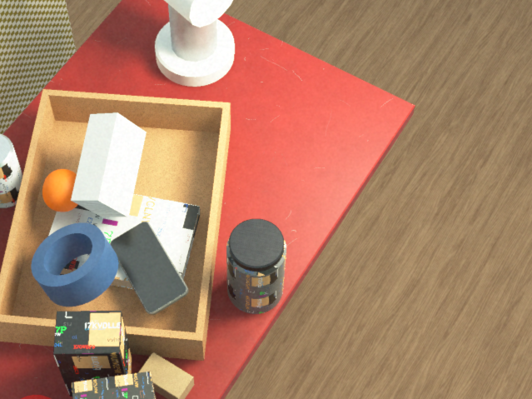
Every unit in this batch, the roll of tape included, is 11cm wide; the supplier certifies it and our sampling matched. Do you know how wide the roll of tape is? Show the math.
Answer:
True size ≈ 11.0 cm (as stated)
Answer: 11.0 cm
